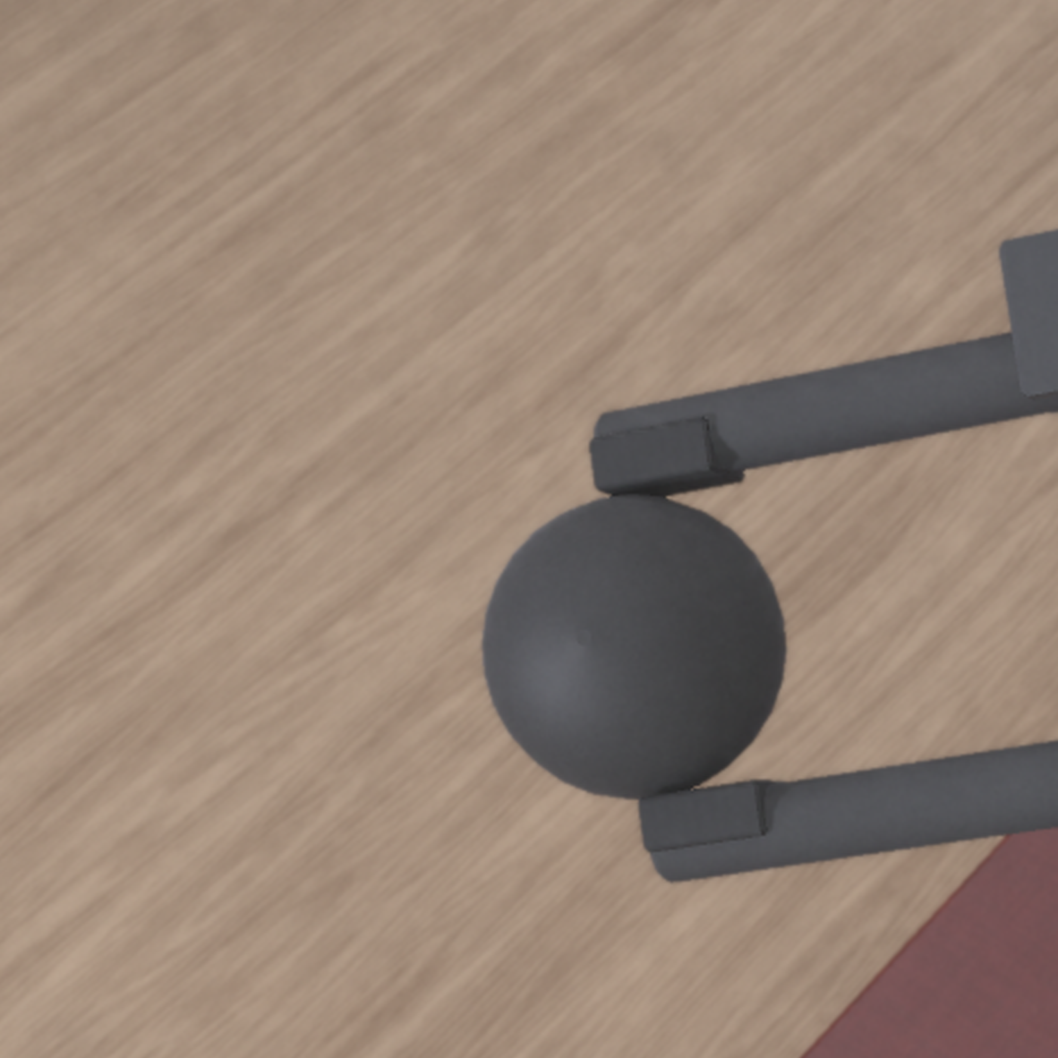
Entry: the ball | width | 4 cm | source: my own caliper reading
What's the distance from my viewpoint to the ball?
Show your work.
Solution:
Real size = 4.0 cm, as given
Edge pixels: (483, 646), (785, 646)
Size in the image = 785 - 483 = 302 px
Focal length ≈ 2850 px
Distance = focal length · real size / size in the image = 2850 · 4.0 / 302 = 37.7 cm
